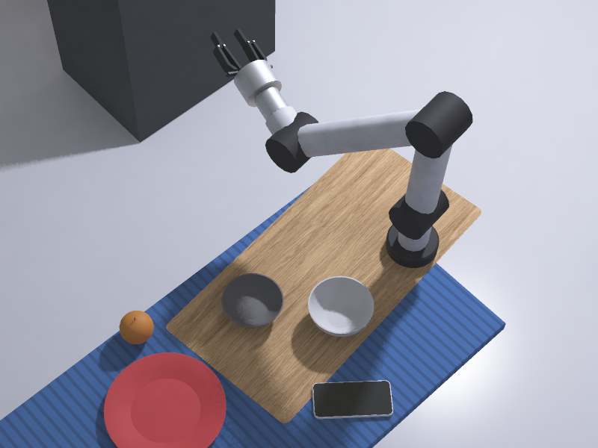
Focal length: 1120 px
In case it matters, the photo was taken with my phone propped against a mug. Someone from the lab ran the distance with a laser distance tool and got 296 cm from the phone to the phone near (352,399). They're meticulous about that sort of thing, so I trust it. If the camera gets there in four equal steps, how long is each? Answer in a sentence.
Going by the figure you gave, it's 74 cm.
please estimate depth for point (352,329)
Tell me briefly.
307 cm.
